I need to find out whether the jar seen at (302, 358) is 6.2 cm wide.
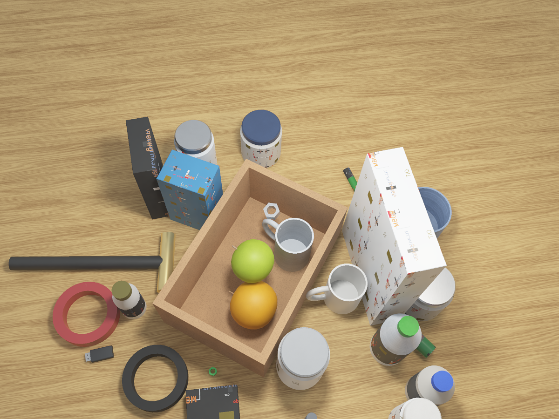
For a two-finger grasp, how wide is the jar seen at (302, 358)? 7.8 cm
